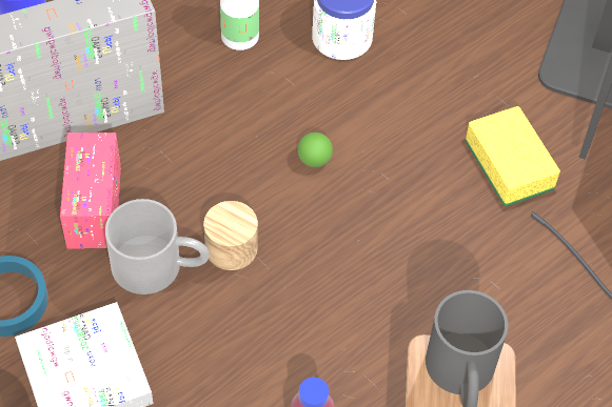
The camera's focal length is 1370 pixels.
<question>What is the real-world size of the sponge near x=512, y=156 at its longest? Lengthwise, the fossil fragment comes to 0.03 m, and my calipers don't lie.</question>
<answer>I'd put the sponge near x=512, y=156 at 0.11 m.</answer>
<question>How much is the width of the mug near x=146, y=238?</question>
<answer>About 0.11 m across.</answer>
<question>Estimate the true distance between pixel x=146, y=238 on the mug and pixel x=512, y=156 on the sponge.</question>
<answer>Looks like 0.45 m.</answer>
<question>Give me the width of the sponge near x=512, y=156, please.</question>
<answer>Something like 0.08 m.</answer>
